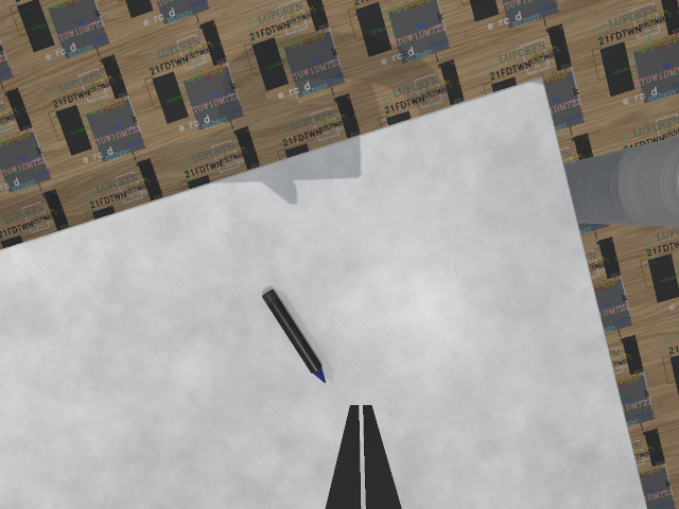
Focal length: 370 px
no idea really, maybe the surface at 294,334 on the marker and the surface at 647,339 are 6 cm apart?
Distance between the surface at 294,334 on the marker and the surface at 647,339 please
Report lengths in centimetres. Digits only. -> 149.1
